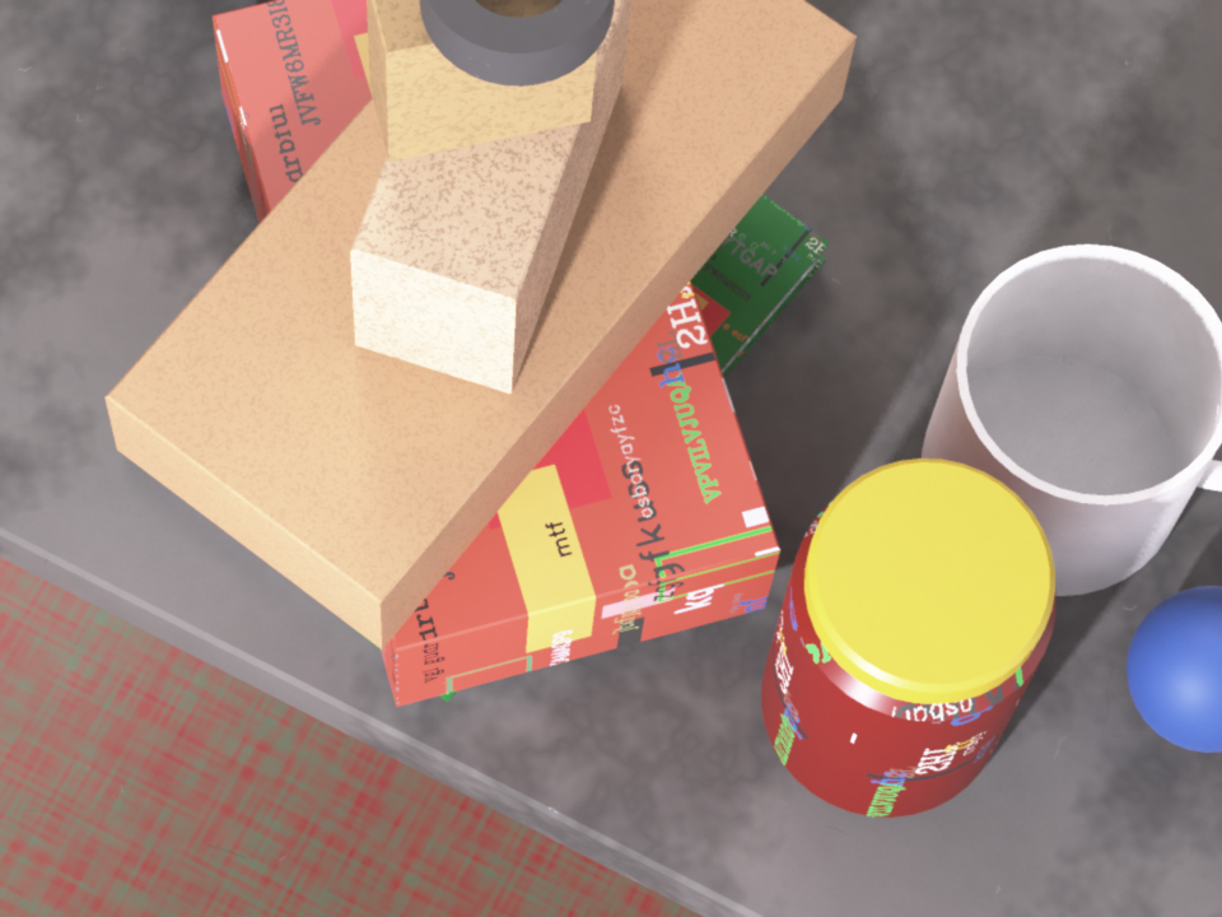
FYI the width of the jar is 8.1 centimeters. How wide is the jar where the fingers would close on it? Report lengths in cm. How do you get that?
True size ≈ 8.1 cm (from the question)
No estimate is needed, so the answer is 8.1 cm.
